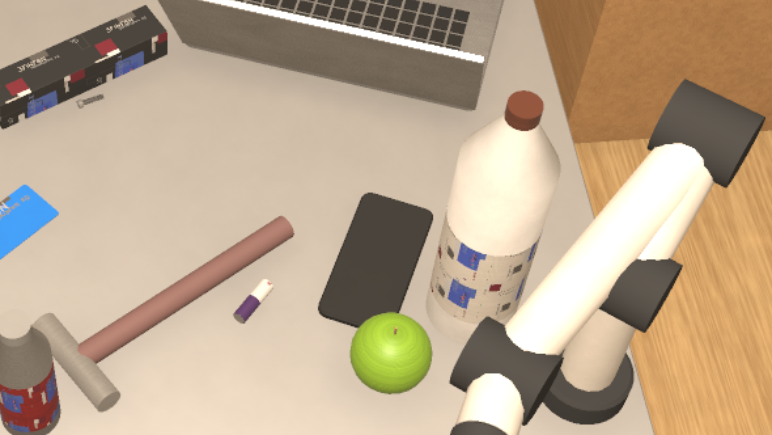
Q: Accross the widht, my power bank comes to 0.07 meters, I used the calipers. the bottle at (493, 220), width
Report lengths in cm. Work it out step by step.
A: Distance from the camera ≈ 134.8 cm
Opposite edges: (448, 203), (541, 232)
Size in pixels = √((541 - 448)² + (232 - 203)²) = 97 px
Focal length ≈ 1540 px
True size = distance from the camera · size in pixels / focal length = 134.8 · 97 / 1540 = 8.5 cm
